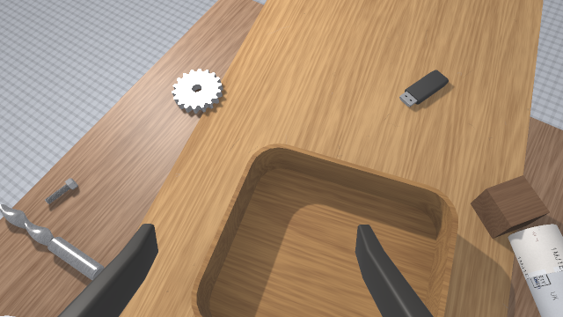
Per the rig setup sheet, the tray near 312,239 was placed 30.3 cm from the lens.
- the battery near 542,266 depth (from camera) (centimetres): 25.9
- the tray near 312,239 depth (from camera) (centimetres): 30.3
